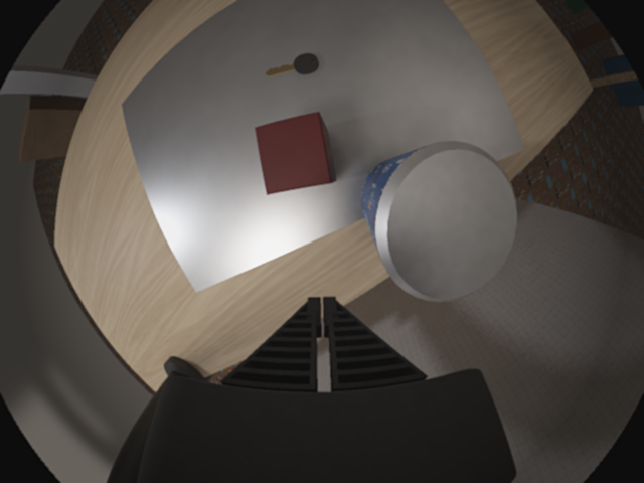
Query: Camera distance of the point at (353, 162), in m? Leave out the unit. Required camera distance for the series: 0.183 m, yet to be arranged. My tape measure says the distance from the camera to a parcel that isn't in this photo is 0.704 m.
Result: 0.18
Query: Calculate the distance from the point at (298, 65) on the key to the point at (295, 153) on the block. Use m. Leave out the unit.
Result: 0.11
